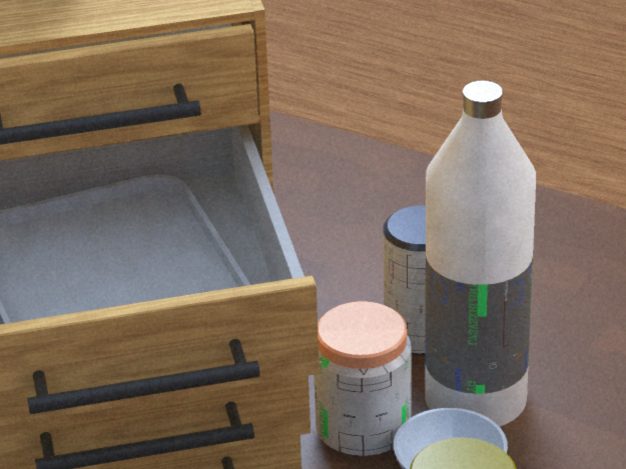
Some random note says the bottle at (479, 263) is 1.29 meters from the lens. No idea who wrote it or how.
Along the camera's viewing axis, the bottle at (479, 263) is 1.67 meters out.
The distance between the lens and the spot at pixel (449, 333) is 1.72 meters.
